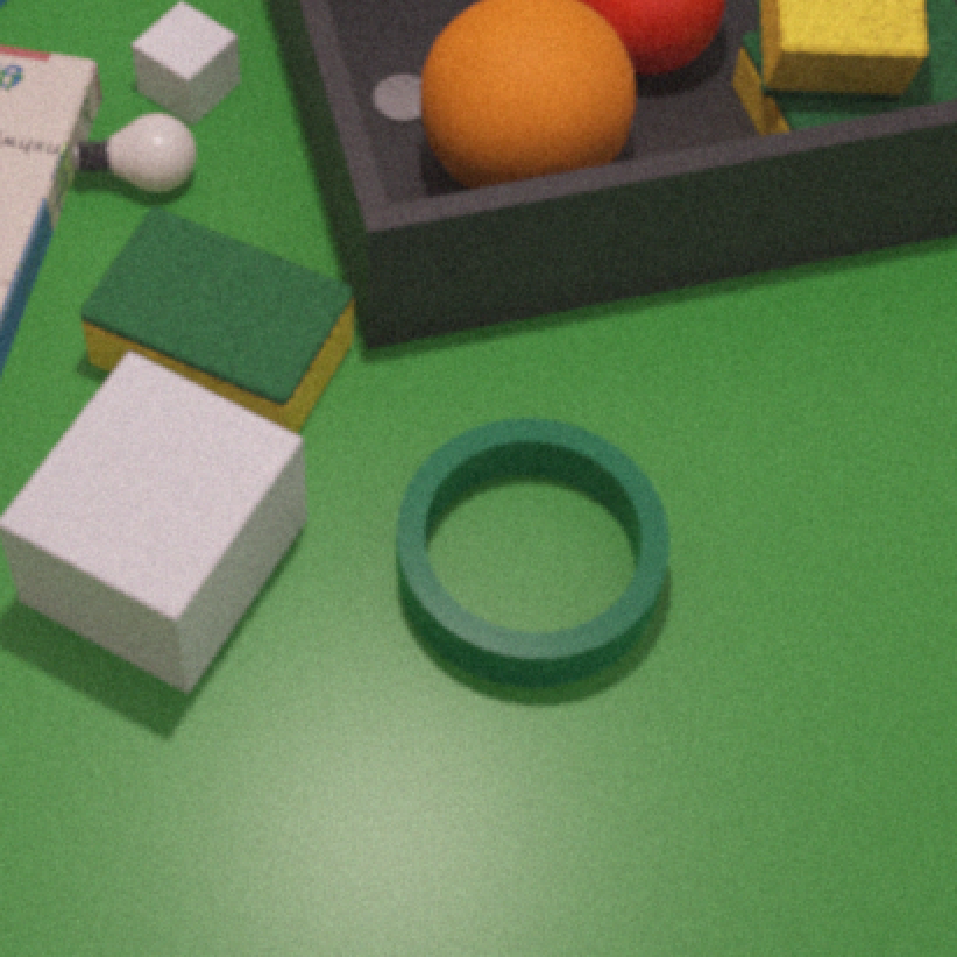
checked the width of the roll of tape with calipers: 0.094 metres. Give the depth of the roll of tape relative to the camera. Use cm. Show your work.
Physical size = 9.4 cm (given)
Opposite edges: (397, 553), (667, 553)
Size in pixels = 667 − 397 = 270 px
Focal length ≈ 2060 px
Depth = focal length × physical size / size in pixels = 2060 × 9.4 / 270 = 71.7 cm
